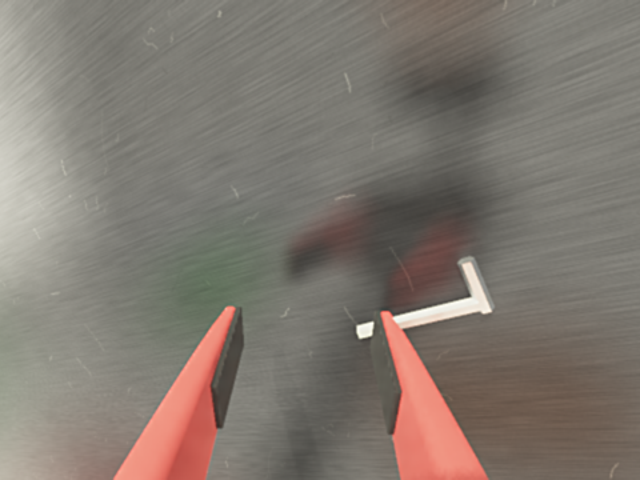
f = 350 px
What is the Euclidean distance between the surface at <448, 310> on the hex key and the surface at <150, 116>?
roughly 13 centimetres
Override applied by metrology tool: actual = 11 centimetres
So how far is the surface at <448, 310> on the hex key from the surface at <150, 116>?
Straight line: 11 centimetres.
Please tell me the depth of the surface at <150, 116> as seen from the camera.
11.2 centimetres.
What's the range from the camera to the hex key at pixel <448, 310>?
10.2 centimetres.
